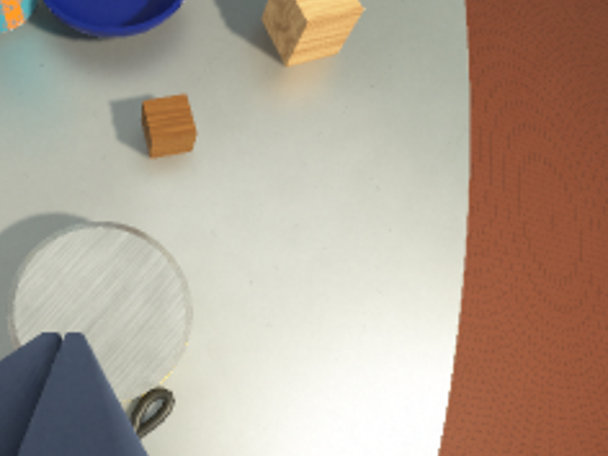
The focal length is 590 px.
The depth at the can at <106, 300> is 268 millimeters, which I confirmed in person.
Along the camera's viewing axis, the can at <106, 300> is 268 millimeters out.
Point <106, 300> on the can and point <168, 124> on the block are 104 millimeters apart.
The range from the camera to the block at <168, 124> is 314 millimeters.
